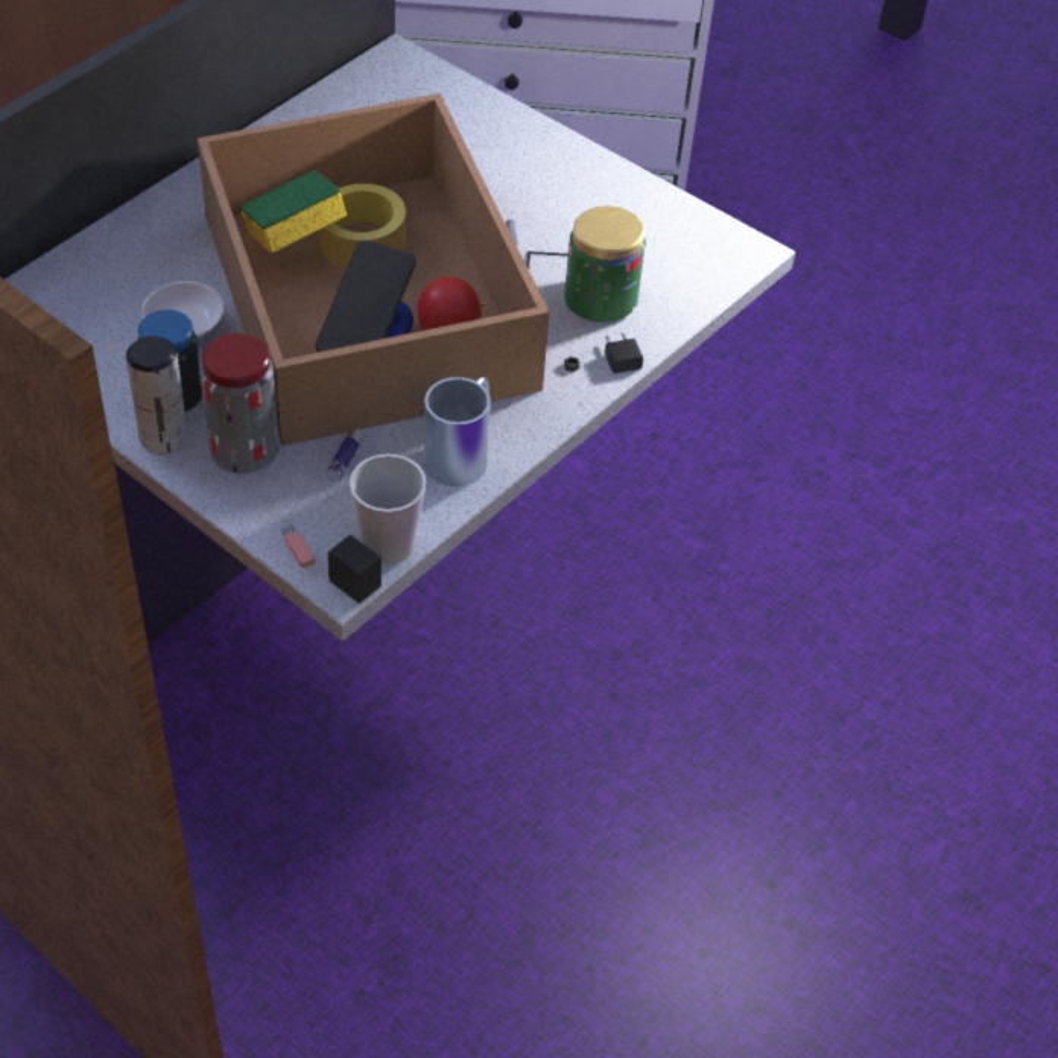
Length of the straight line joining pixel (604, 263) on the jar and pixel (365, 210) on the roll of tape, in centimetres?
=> 33 cm
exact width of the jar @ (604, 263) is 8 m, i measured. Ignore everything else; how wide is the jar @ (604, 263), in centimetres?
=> That 8 m doesn't fit this picture. I'd estimate 8 cm.
